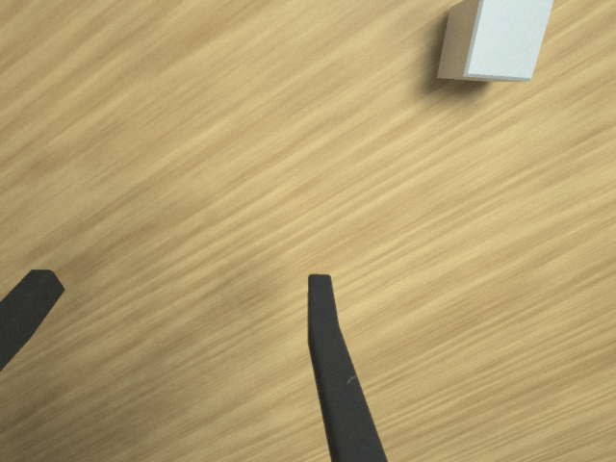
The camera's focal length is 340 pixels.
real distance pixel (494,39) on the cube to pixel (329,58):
7.5 centimeters
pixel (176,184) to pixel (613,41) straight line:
24.9 centimeters
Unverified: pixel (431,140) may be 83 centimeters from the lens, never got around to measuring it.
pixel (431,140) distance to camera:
19.7 centimeters
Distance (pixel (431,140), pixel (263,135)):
9.5 centimeters
